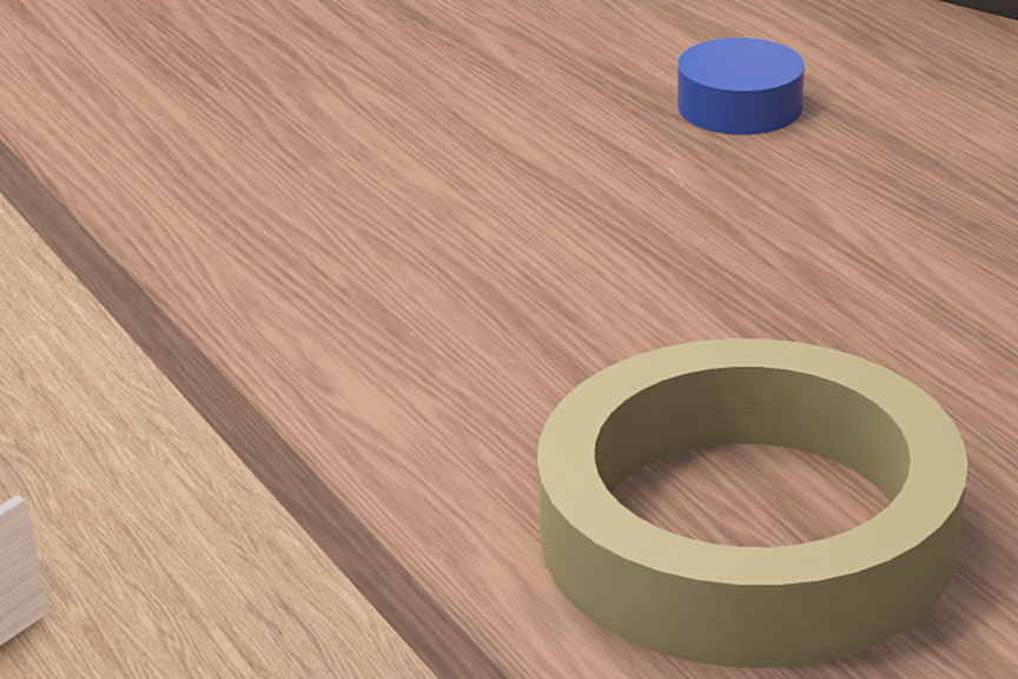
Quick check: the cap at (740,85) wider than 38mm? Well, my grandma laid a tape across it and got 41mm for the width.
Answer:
Yes
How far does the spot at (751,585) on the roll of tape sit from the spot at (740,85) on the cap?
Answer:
About 271mm
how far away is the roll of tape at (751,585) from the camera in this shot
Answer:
About 458mm
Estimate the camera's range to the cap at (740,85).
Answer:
About 684mm
